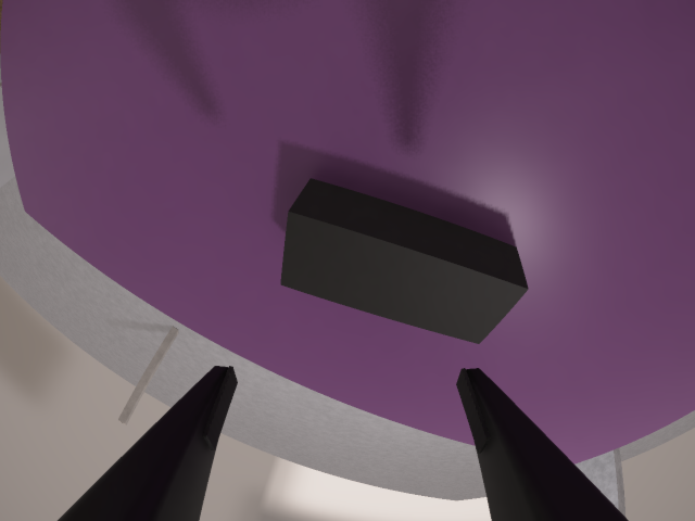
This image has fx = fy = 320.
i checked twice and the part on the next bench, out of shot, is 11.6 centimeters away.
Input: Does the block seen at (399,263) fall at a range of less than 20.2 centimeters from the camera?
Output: Yes
